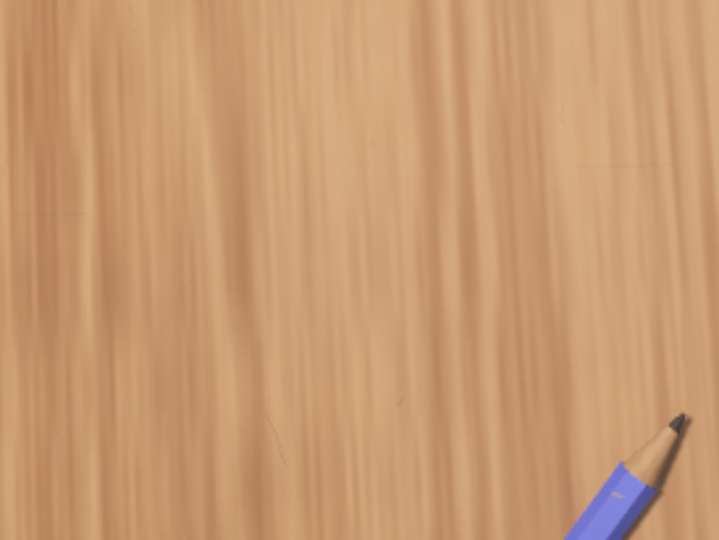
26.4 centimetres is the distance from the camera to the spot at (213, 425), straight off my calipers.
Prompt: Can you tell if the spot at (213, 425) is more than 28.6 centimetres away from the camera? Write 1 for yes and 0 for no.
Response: 0

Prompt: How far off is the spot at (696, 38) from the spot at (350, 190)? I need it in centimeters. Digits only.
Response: 7.9

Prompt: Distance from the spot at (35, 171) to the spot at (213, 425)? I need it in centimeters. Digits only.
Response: 7.2

